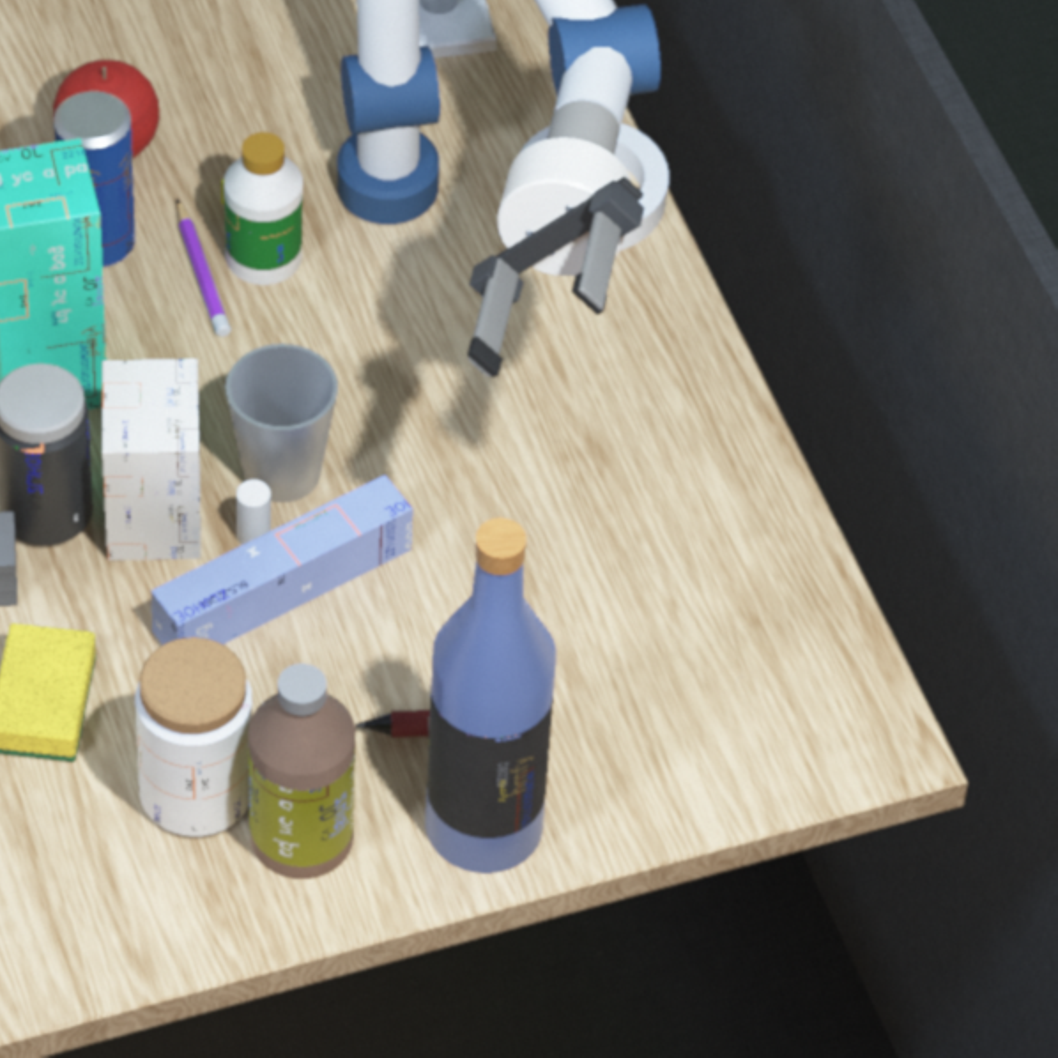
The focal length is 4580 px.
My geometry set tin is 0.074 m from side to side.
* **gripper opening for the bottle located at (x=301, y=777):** 0.06 m
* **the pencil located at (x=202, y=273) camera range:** 3.23 m
